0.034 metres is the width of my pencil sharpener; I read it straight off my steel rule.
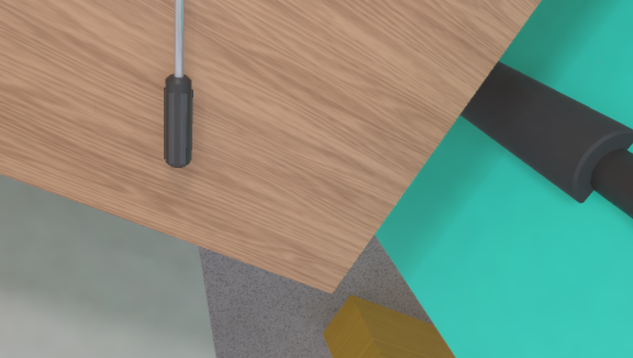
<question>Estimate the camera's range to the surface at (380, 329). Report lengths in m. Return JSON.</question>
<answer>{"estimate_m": 1.548}</answer>
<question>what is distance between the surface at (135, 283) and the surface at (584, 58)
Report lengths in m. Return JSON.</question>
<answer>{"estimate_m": 0.658}</answer>
